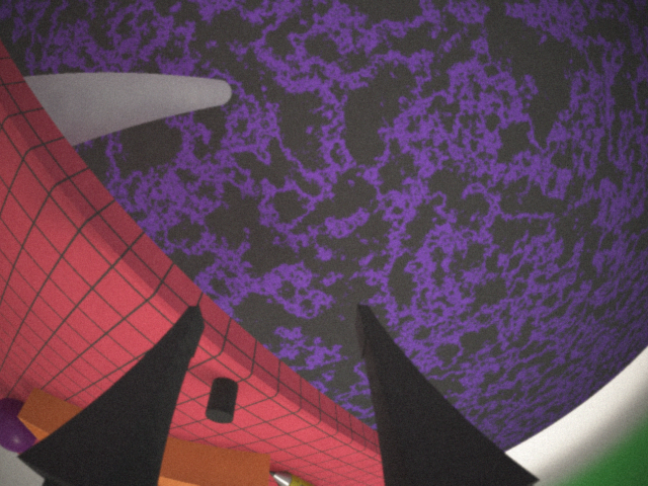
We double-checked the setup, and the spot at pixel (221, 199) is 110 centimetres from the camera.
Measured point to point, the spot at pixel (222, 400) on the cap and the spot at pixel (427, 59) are 114.4 centimetres apart.
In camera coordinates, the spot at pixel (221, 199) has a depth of 110 centimetres.
